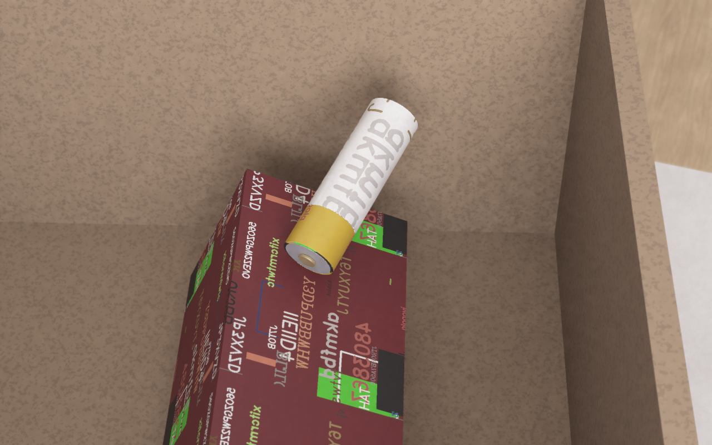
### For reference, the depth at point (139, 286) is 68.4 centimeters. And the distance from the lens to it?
68.4 centimeters

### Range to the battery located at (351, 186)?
56.1 centimeters

